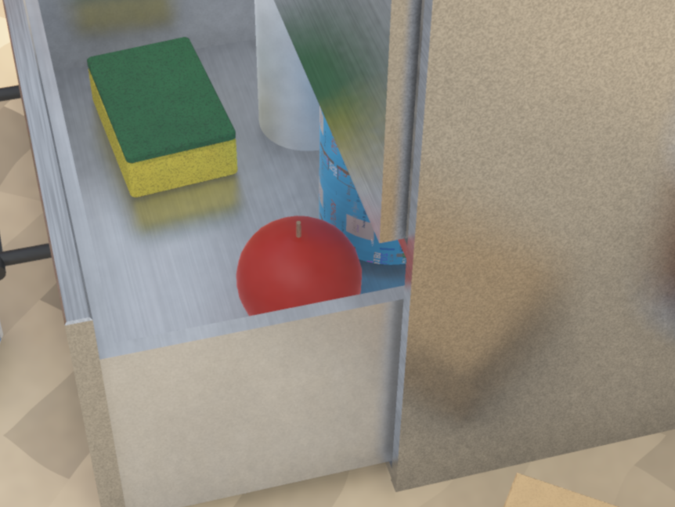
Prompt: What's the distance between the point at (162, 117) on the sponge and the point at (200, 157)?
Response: approximately 37 millimeters

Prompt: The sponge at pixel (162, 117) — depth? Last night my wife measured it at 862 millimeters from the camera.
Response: 862 millimeters

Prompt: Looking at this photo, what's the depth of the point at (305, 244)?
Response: approximately 739 millimeters

